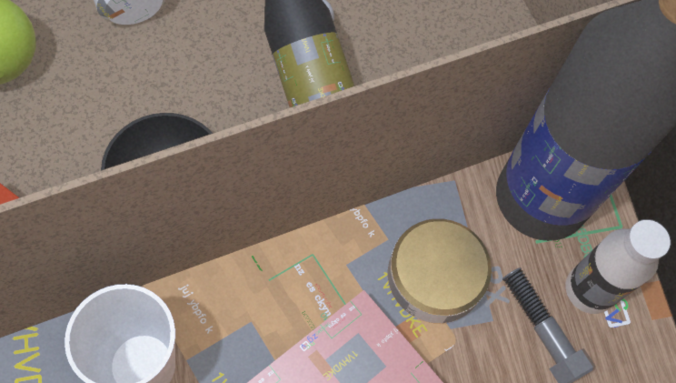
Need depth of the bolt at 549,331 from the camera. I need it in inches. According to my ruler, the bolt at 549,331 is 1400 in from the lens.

It looks closer to 27.6 in, so I'd double-check that 1400 in.

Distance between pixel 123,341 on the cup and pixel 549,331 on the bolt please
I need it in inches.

13.8 in

